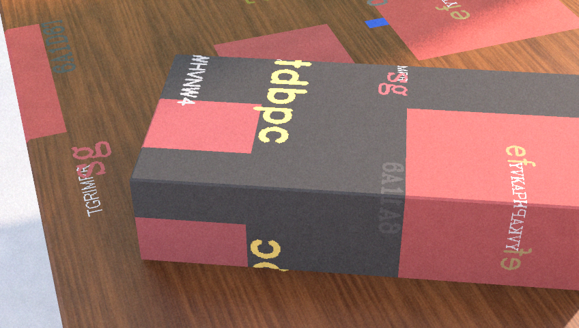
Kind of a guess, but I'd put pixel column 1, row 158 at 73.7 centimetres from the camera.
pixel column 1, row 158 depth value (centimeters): 145.6
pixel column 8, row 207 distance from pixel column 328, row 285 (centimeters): 109
